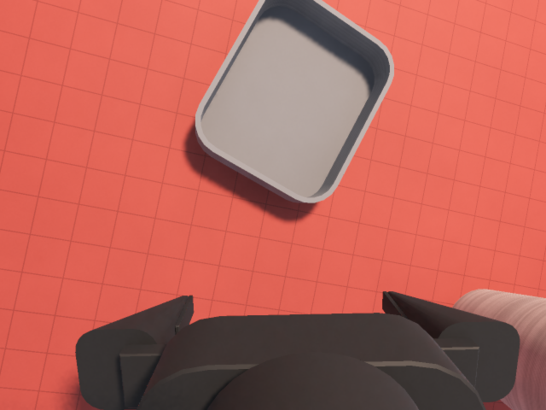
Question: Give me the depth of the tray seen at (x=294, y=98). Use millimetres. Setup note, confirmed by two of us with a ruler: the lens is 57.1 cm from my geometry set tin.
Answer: 218 mm

